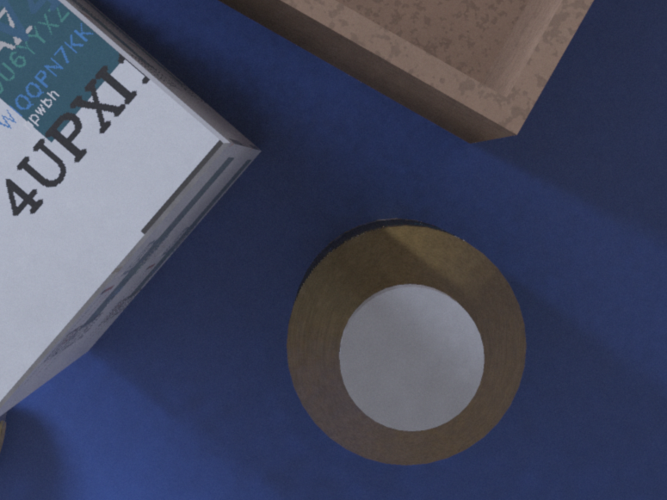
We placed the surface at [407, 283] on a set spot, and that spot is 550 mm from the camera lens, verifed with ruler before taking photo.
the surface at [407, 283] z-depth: 550 mm
